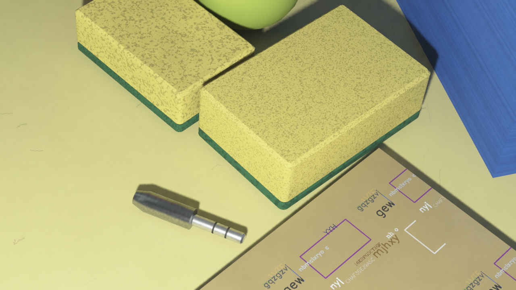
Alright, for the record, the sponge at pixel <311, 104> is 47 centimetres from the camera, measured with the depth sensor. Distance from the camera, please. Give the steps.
Distance from the camera ~ 47.0 cm (your figure)
So the depth is 47.0 cm.
